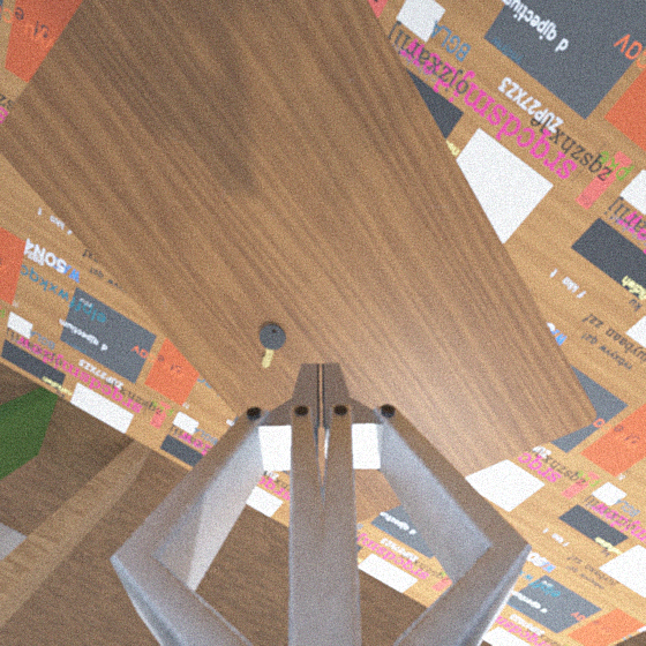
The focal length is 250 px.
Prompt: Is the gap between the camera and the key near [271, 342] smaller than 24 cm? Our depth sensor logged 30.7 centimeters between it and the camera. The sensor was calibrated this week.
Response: nope

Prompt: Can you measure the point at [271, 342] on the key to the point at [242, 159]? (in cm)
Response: ~19.6 cm

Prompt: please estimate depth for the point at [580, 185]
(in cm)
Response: ~23.8 cm

